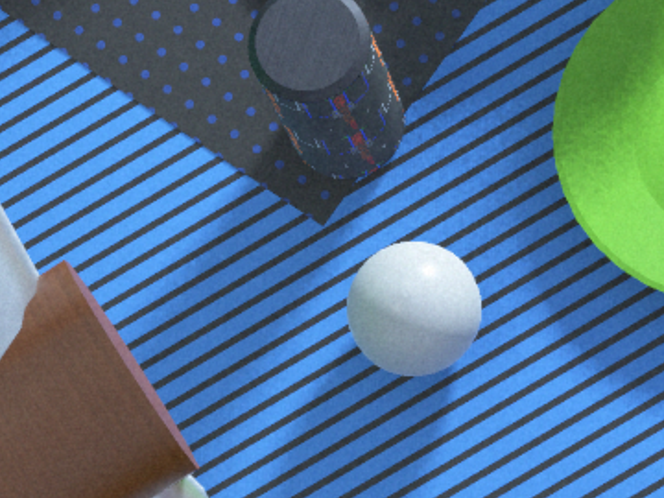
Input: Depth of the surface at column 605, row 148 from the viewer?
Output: around 1.75 m
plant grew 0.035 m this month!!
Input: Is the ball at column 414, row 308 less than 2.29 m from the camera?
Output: yes
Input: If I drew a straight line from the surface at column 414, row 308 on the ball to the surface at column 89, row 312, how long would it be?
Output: around 0.38 m
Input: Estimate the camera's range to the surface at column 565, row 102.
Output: around 1.75 m
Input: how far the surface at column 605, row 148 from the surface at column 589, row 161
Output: around 0.01 m
